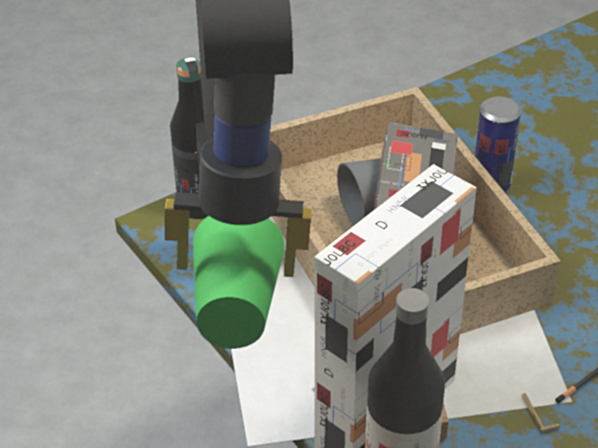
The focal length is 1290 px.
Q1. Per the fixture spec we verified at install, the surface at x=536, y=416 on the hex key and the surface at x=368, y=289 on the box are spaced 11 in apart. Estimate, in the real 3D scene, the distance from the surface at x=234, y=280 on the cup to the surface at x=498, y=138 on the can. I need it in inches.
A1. about 20.4 in

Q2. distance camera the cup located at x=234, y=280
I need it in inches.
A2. about 36.1 in

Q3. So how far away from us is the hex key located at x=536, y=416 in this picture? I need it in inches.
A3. about 46.4 in

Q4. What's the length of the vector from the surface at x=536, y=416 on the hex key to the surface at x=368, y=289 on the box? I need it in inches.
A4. 11 in

